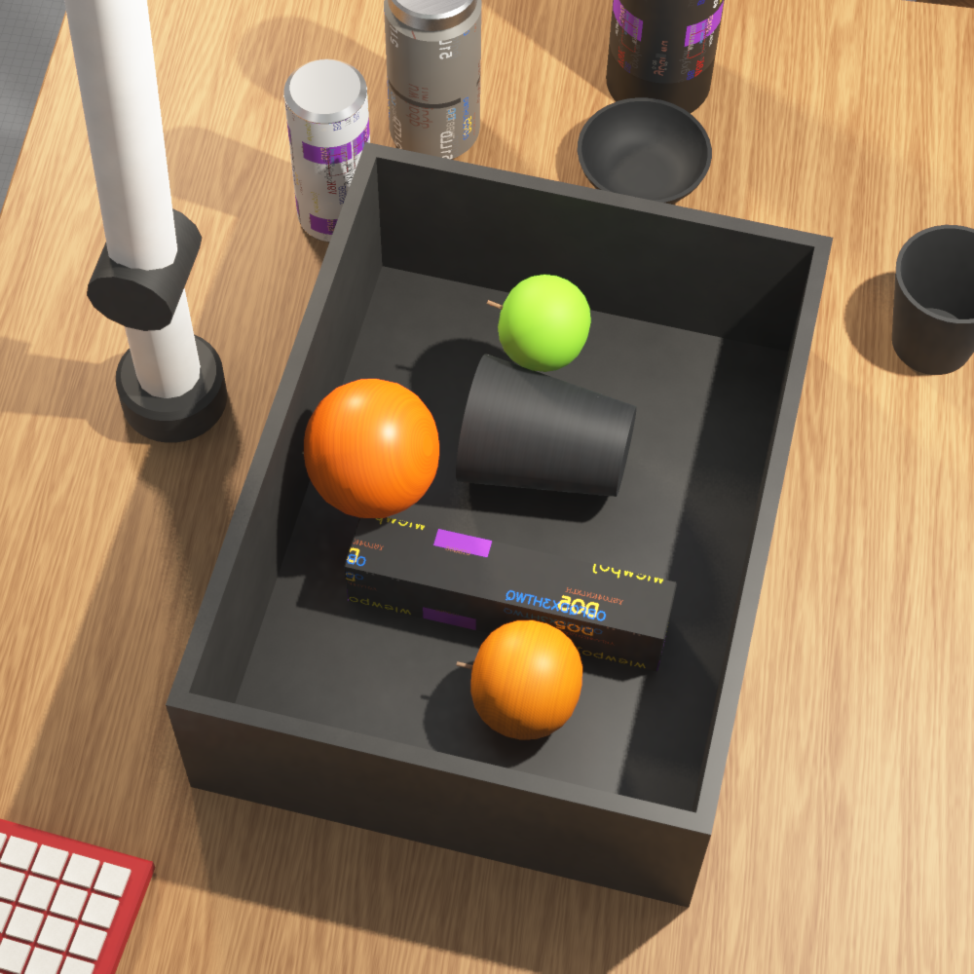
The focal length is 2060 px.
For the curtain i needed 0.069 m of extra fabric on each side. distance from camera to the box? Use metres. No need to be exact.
1.2 m
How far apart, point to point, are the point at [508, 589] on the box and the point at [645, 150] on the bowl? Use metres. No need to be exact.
0.4 m
